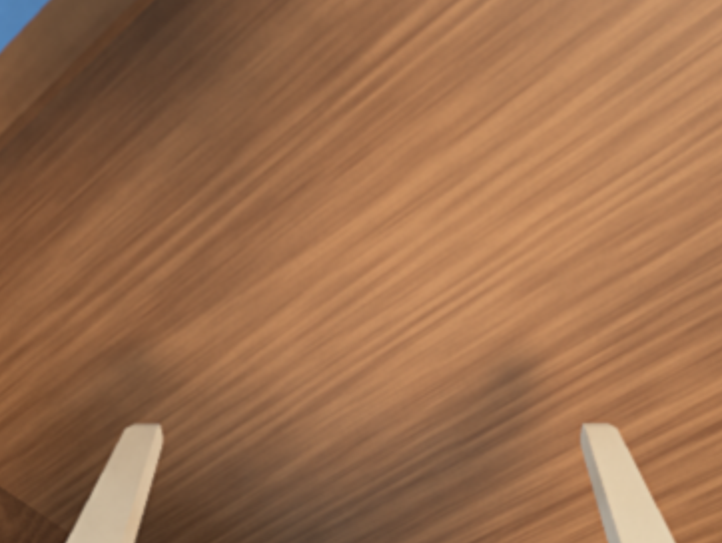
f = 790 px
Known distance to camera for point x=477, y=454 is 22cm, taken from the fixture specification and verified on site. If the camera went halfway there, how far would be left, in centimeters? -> 11
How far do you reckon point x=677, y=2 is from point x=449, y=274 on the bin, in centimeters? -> 7.6
